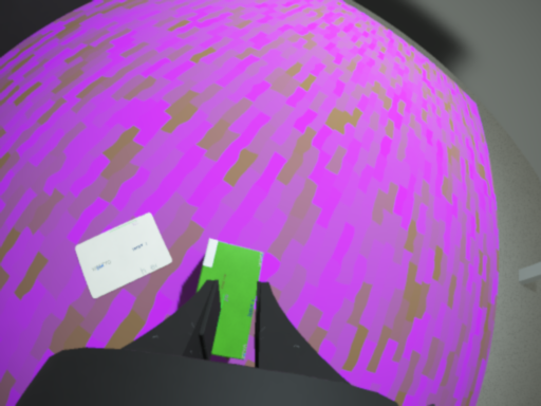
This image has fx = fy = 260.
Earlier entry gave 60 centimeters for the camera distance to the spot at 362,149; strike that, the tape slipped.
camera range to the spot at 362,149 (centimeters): 35.9
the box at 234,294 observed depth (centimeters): 18.2
